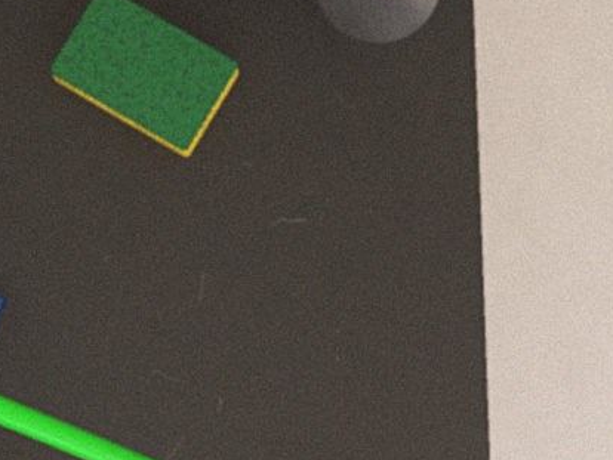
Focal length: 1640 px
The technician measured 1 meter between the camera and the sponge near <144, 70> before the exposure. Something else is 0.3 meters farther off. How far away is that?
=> 1.3 meters.
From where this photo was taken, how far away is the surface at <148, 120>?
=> Roughly 0.996 meters.
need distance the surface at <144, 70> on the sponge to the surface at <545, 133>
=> Roughly 1.031 meters.
